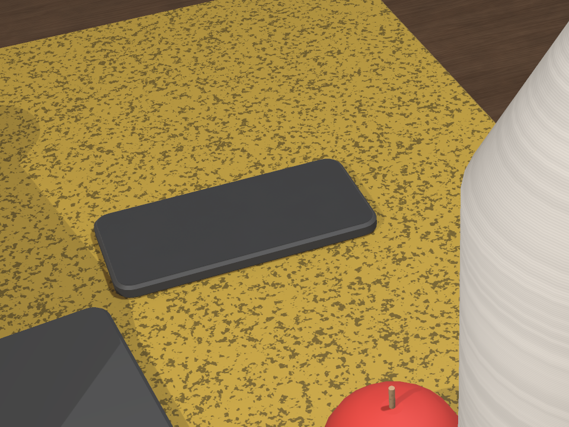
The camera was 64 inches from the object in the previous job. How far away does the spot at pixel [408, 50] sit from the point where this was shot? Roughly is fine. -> About 33 inches from the camera.
